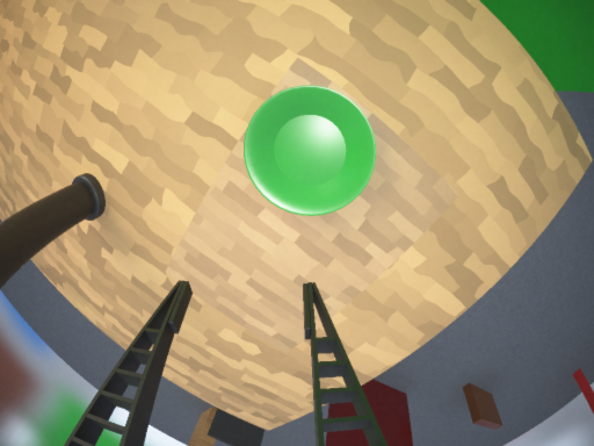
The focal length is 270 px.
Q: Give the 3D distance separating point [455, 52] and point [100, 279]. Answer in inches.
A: They're about 30 inches apart.
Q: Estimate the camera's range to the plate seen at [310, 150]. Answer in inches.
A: Maybe 13 inches.
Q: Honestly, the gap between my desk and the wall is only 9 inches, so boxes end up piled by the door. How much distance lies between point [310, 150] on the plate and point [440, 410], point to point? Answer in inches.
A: ~97 inches
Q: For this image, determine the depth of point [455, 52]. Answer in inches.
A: 10 inches, roughly.
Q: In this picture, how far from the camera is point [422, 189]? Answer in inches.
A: Somewhere near 13 inches.
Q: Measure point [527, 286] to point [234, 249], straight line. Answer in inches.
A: It comes to 64 inches.
